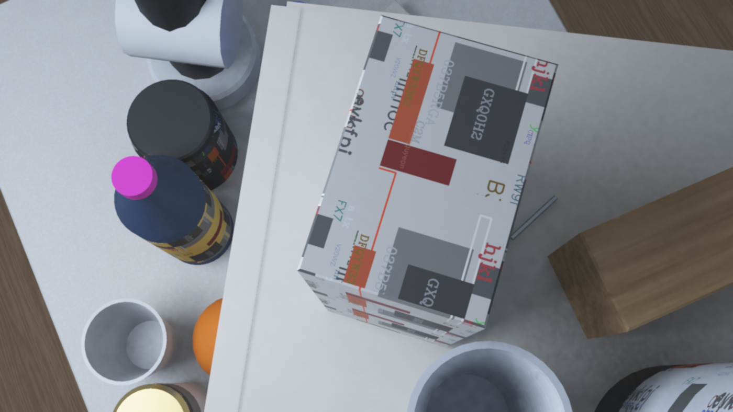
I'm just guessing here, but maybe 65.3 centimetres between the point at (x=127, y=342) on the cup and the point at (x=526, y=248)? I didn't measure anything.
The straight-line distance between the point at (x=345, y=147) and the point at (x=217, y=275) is 54.2 centimetres.
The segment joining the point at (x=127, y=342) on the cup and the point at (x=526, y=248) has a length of 47.8 centimetres.
